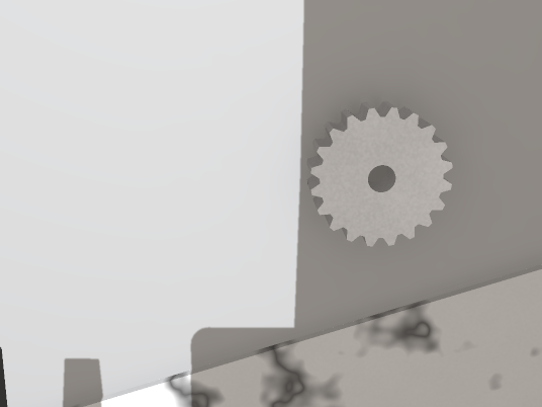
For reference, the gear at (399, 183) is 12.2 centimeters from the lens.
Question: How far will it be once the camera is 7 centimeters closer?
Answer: 5.2 centimeters

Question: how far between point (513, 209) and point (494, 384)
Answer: ~3.5 centimeters

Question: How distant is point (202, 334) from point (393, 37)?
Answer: ~6.3 centimeters

